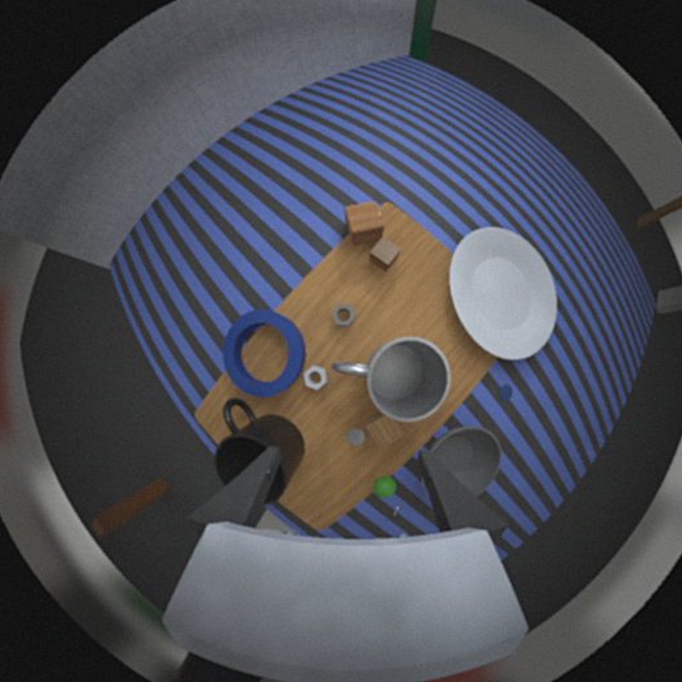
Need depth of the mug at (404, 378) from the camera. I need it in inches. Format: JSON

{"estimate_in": 11.5}

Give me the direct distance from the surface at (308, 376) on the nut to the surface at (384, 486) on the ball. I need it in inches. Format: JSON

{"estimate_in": 6.7}

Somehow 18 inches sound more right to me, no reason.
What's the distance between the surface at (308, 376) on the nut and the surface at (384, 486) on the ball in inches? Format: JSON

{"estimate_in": 6.7}

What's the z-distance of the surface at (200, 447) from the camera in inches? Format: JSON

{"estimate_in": 42.8}

